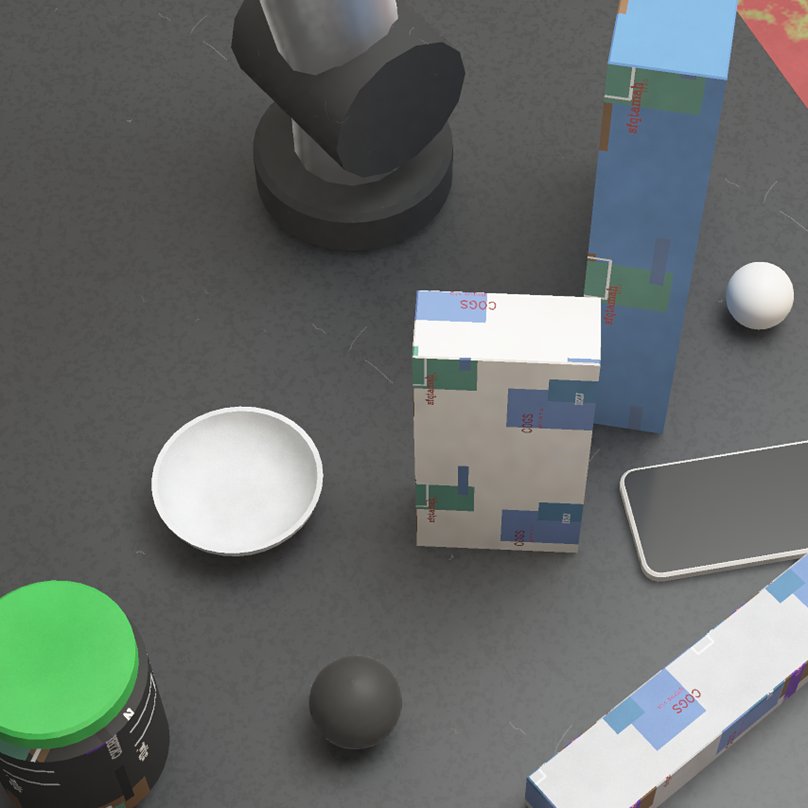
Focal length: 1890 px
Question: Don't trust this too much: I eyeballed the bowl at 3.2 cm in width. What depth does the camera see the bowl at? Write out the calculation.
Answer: Actual size ≈ 9.3 cm
Edges: (151, 481), (322, 481)
Apparent size = 322 − 151 = 171 px
Depth = focal length × actual size / apparent size = 1890 × 9.3 / 171 = 102.8 cm
